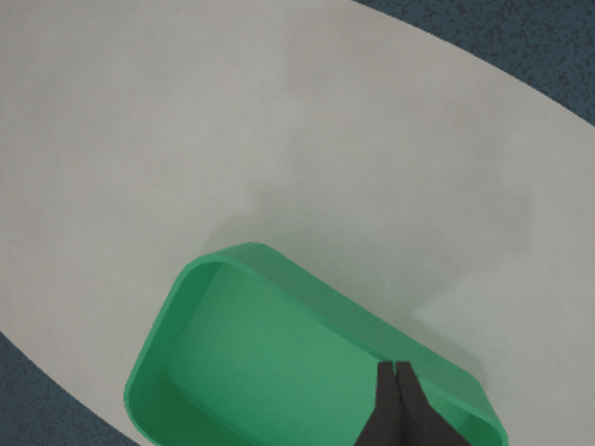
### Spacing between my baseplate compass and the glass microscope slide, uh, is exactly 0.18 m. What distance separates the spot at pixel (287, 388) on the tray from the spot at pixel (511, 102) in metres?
0.157

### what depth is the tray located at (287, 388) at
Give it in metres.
0.167

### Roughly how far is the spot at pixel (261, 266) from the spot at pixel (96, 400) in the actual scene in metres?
0.146

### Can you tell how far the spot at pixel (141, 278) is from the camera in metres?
0.182

